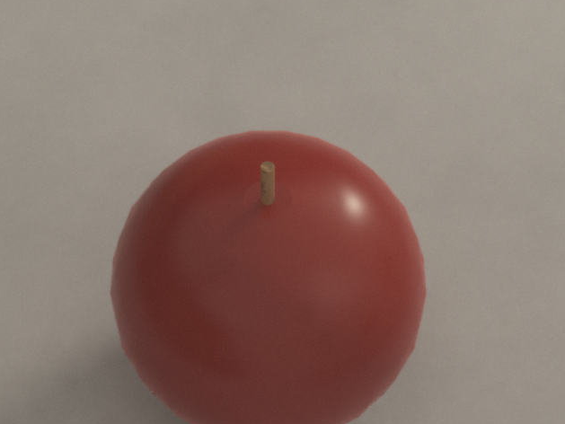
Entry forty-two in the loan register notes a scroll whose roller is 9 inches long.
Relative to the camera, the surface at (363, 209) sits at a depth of 10 inches.
